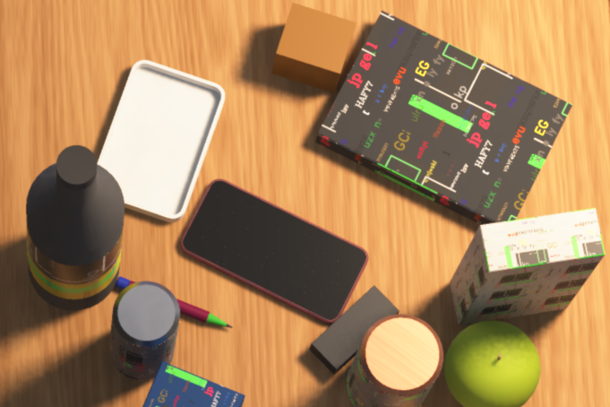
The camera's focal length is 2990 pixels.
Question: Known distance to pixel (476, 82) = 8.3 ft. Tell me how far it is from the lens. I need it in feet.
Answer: 8.3 ft

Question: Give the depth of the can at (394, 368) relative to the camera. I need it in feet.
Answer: 7.7 ft

